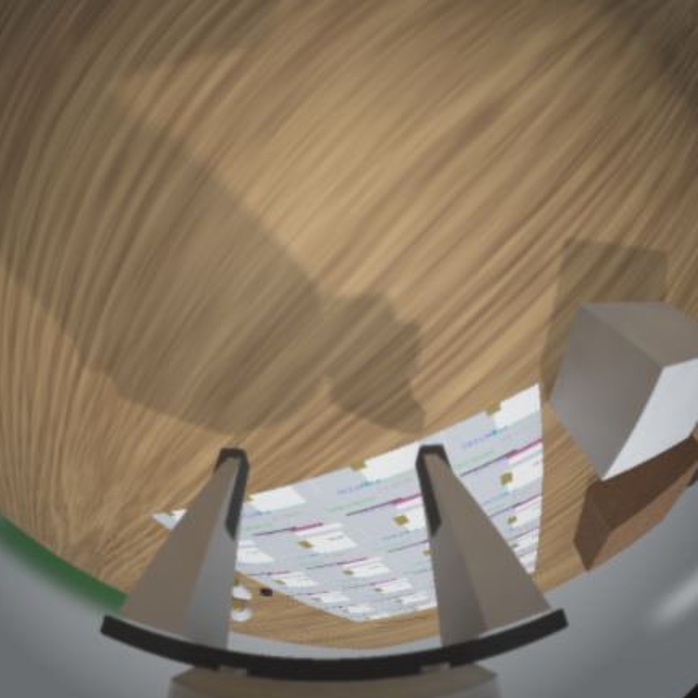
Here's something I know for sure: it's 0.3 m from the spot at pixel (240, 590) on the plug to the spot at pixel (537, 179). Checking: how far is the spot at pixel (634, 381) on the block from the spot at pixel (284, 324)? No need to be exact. ~0.11 m
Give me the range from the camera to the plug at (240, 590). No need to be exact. ~0.19 m
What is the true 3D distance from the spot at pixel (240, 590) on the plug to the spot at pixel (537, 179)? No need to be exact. 0.3 m
